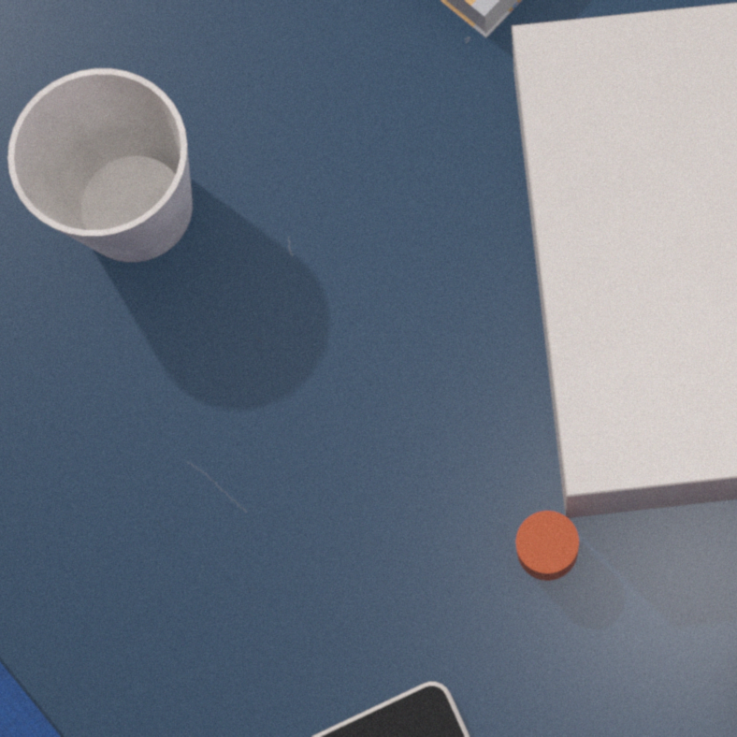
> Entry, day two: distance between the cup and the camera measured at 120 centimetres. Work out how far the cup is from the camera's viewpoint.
It's 120 centimetres.
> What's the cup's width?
11 centimetres
